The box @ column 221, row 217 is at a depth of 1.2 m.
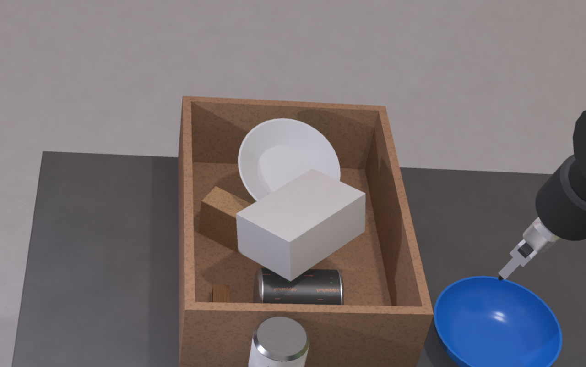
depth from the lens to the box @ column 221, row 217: 1.2 m.
